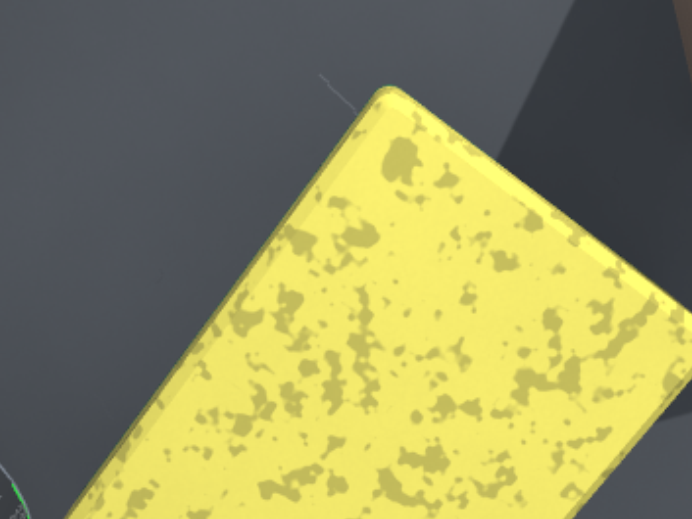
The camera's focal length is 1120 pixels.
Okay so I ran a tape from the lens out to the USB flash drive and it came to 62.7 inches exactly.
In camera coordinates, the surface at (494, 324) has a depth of 6.6 inches.
